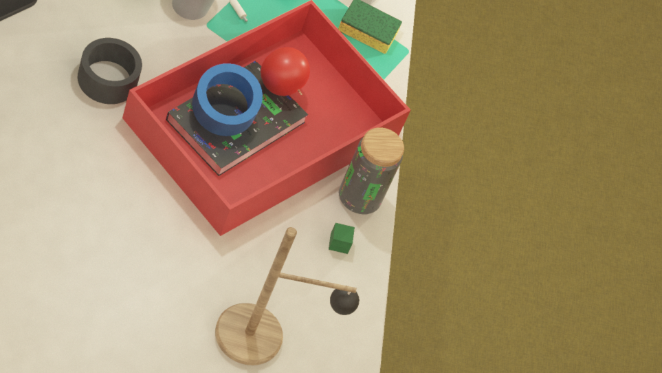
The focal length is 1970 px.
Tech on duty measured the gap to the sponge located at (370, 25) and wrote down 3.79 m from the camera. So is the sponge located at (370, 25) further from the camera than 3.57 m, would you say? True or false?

true

